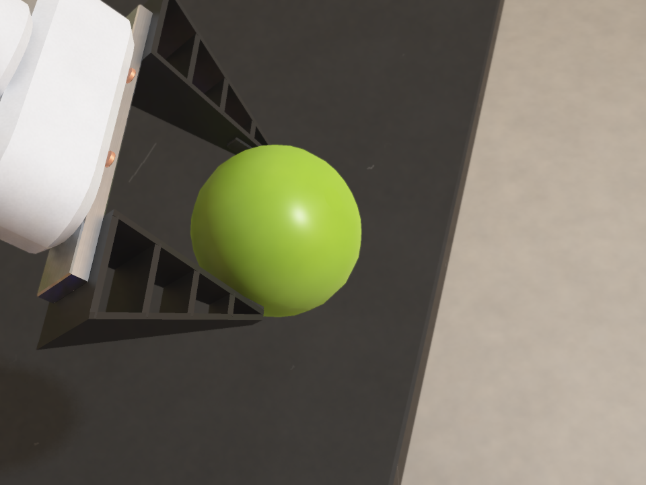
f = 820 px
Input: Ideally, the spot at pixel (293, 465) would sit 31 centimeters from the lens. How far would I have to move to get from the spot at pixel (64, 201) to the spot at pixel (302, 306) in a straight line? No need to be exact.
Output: ~9 centimeters
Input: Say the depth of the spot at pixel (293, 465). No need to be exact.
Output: ~42 centimeters
